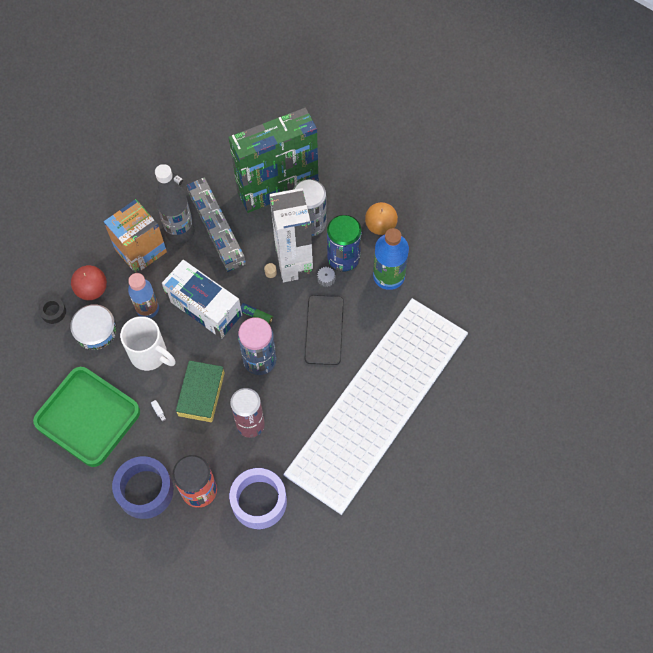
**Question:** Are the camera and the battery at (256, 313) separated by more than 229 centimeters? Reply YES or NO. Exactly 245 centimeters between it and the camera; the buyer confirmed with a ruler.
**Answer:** YES.

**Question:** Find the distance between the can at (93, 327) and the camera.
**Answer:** Depth: 242 centimeters.

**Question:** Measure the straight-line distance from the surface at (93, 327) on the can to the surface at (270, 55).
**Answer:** Straight line: 87 centimeters.

